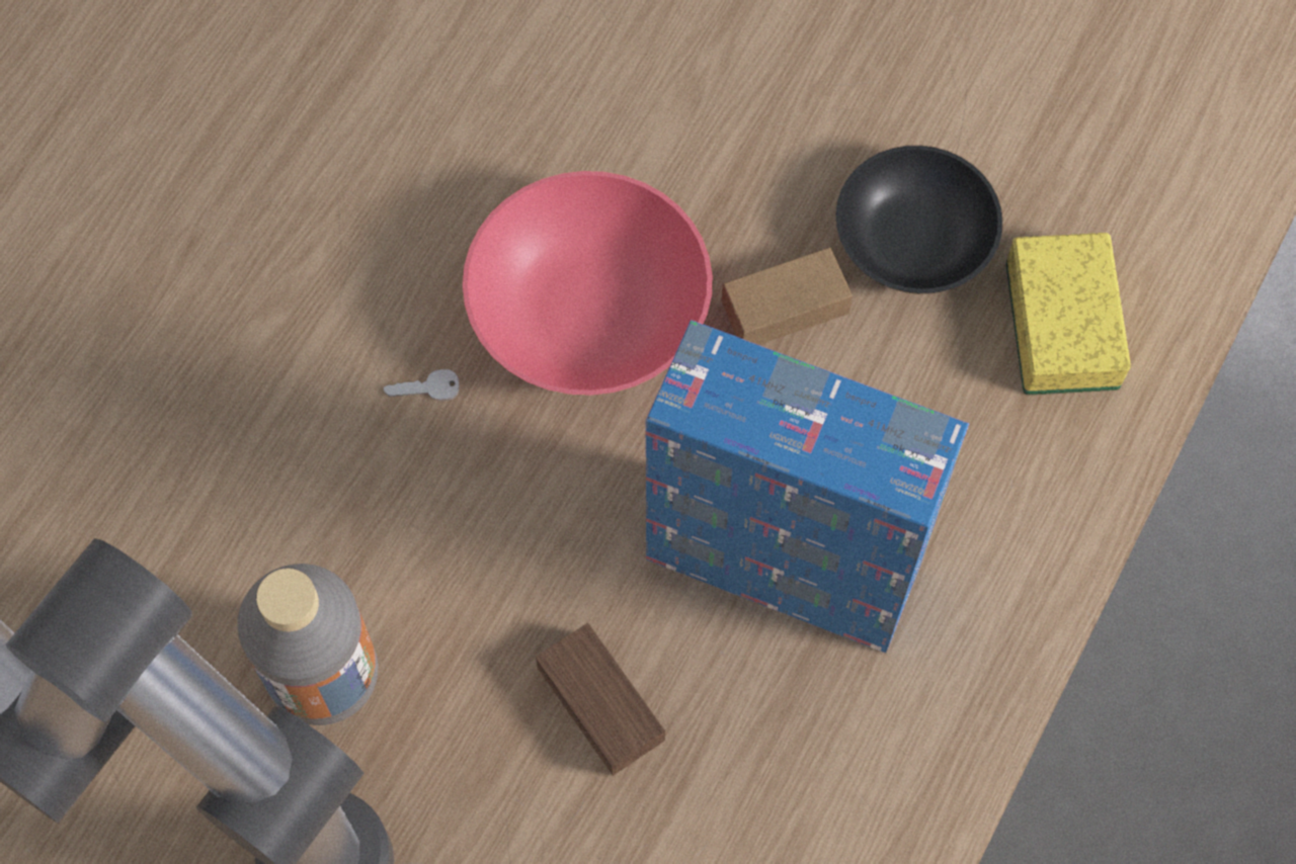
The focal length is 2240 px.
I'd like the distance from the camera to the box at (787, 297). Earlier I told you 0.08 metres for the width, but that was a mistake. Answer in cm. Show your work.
Real size ≈ 4.1 cm
Opposite edges: (775, 266), (797, 330)
Size in the image = √((797 - 775)² + (330 - 266)²) = 68 px
Distance = focal length · real size / size in the image = 2240 · 4.1 / 68 = 135.1 cm
